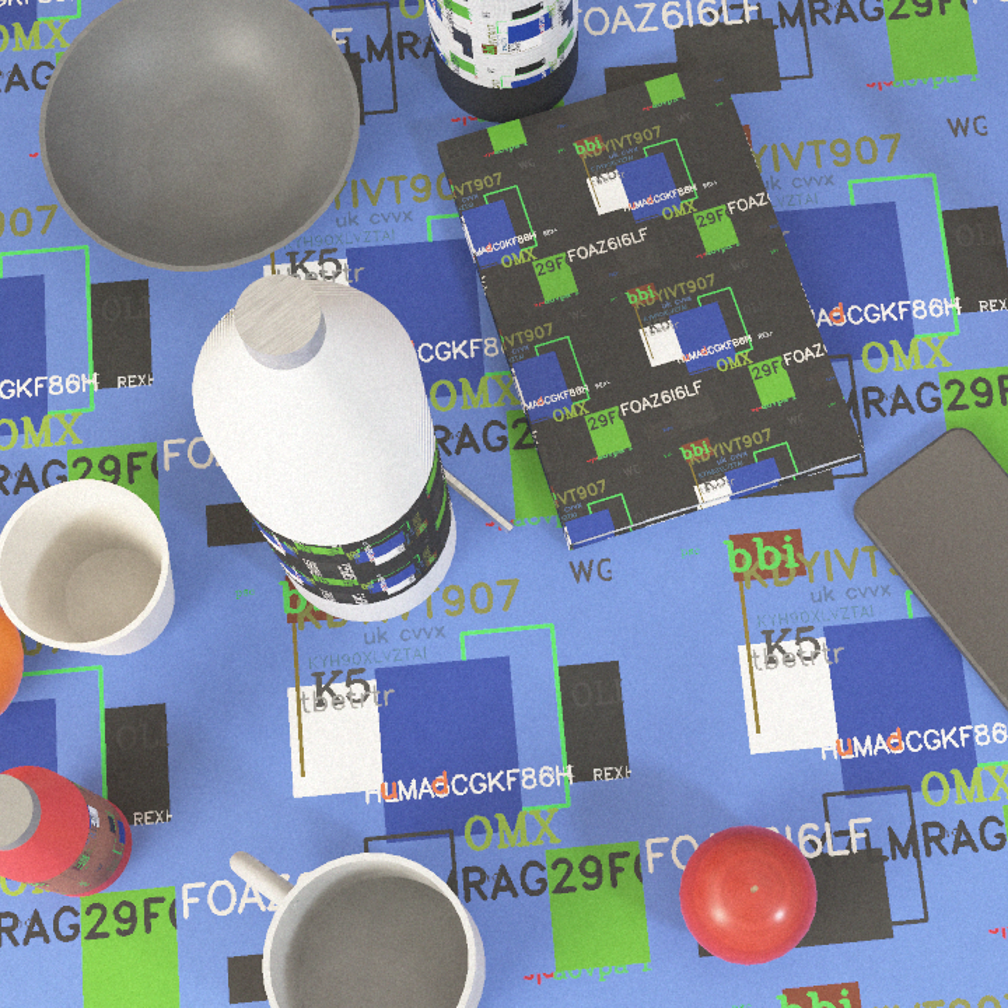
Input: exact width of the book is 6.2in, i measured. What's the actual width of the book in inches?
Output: 6.2in
